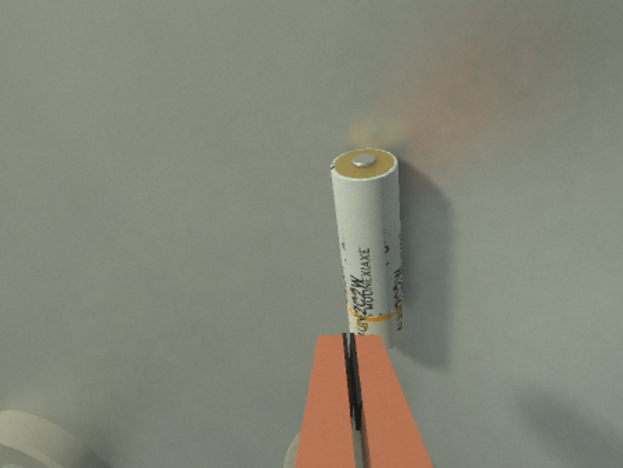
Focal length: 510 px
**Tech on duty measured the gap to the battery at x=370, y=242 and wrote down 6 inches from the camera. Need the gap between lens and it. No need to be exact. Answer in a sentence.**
The depth is 6 inches.

